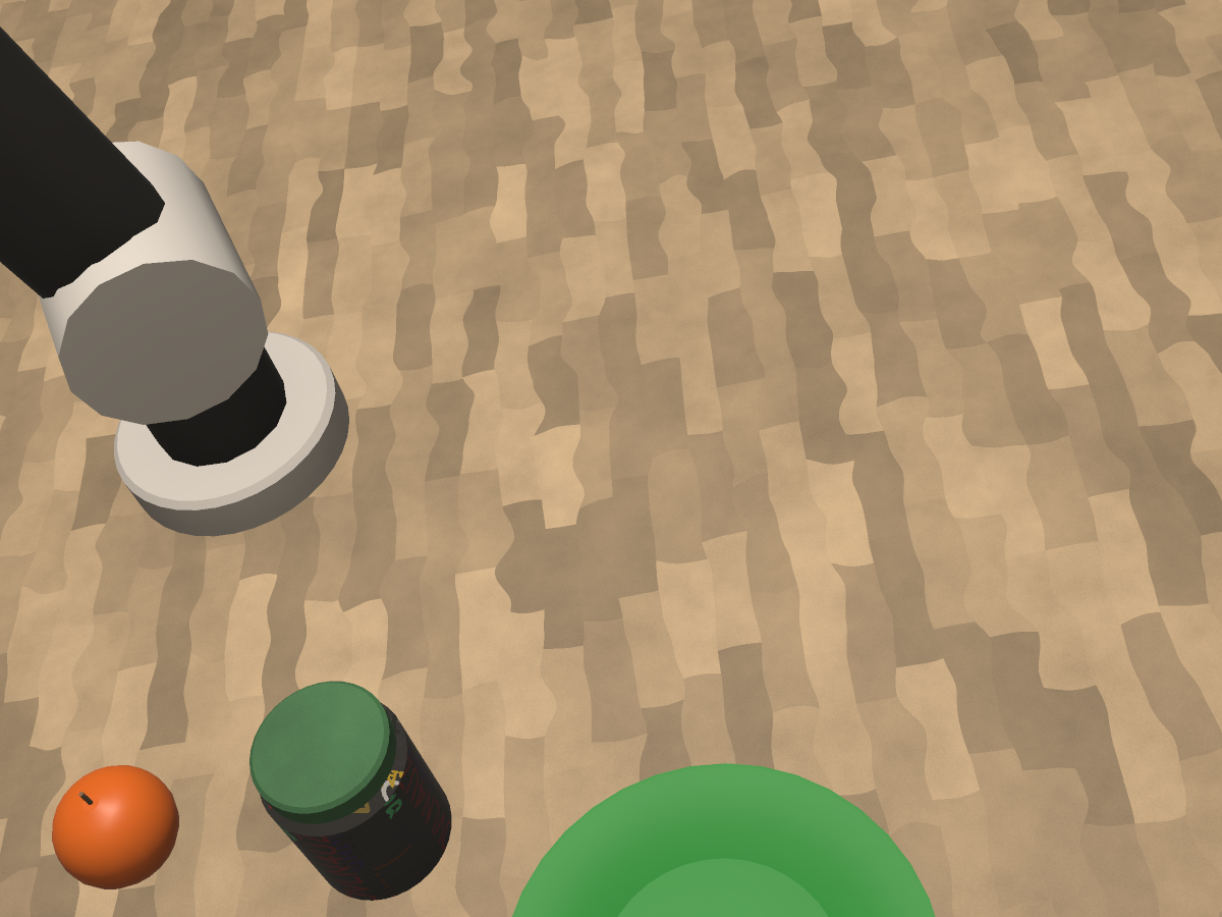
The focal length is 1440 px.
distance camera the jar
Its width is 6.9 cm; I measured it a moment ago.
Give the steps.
True size = 6.9 cm (given)
Opposite edges: (293, 841), (411, 739)
Apparent size = √((411 − 293)² + (841 − 739)²) = 156 px
Distance from the camera = focal length × true size / apparent size = 1440 × 6.9 / 156 = 63.7 cm
